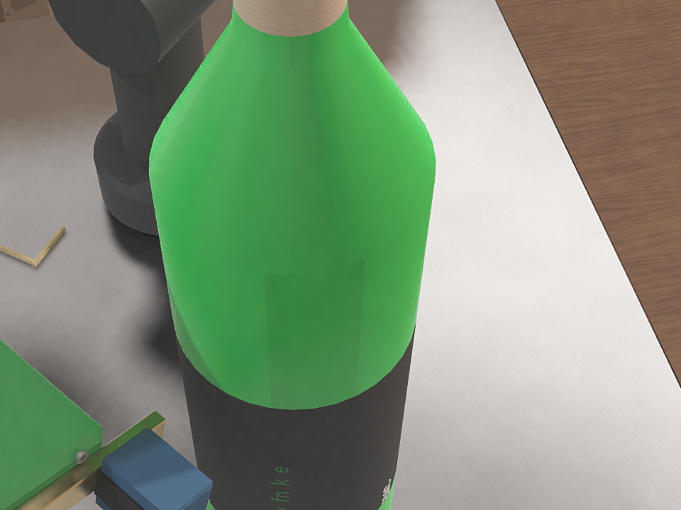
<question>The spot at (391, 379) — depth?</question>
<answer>15.8 inches</answer>
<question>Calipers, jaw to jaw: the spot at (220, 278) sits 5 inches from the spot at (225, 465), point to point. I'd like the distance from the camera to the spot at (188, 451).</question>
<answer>21.6 inches</answer>
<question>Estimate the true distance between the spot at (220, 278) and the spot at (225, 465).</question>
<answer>5 inches</answer>
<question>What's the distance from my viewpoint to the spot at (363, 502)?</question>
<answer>18.3 inches</answer>
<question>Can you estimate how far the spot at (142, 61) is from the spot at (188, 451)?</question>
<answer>7.3 inches</answer>
